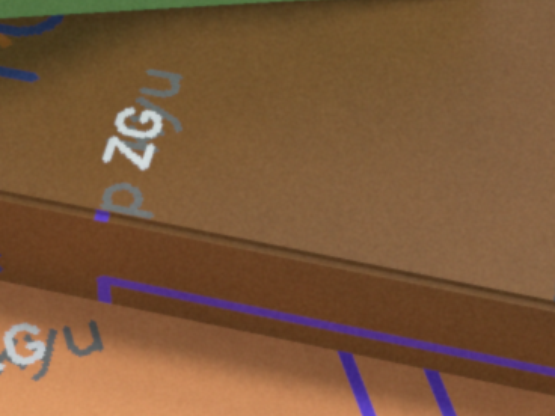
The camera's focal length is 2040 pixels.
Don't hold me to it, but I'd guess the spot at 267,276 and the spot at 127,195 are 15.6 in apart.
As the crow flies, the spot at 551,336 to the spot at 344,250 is 1.1 in.
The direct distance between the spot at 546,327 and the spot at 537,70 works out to 1.6 in.
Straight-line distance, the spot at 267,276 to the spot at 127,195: 0.8 in.
